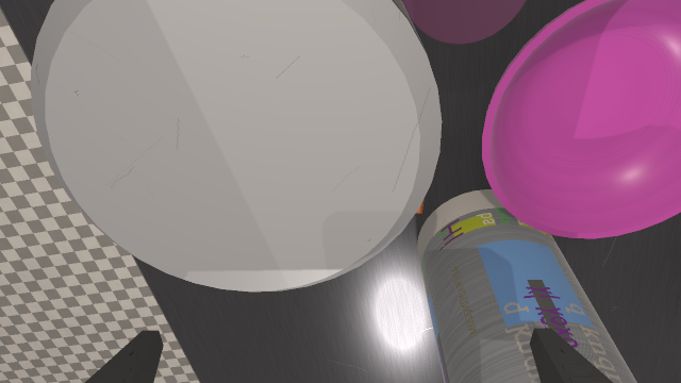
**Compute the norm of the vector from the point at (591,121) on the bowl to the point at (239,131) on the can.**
17.5 centimeters

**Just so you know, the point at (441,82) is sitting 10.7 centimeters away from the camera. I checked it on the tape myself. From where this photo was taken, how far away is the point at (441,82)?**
10.7 centimeters

